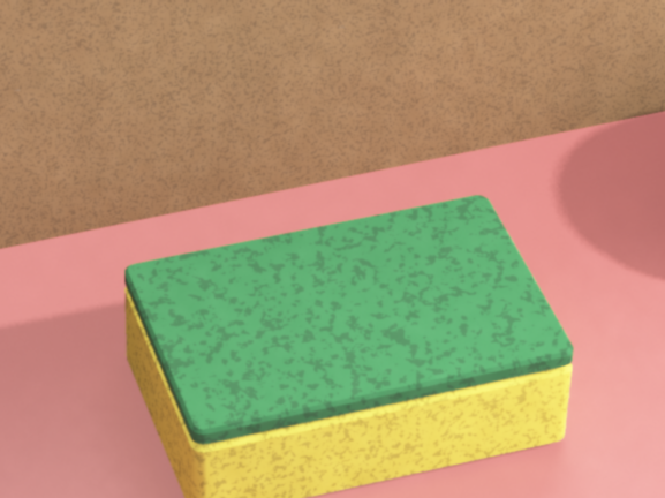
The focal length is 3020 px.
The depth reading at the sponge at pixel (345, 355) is 33.5 in.
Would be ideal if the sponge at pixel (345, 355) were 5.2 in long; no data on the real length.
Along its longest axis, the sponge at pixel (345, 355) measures 4.8 in.
